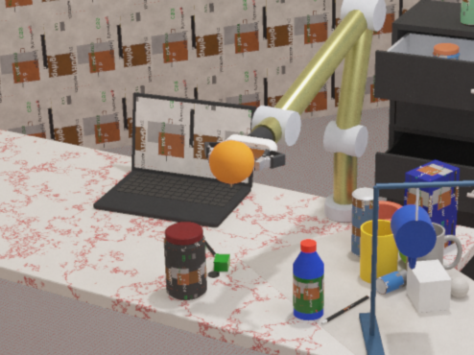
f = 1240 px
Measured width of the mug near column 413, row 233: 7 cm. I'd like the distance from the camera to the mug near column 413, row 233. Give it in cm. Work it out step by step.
Physical span = 7.0 cm, as given
Opposite edges: (395, 243), (433, 227)
Apparent span = √((433 - 395)² + (243 - 227)²) = 41 px
Distance from the camera = focal length · physical span / apparent span = 1240 · 7.0 / 41 = 211.7 cm
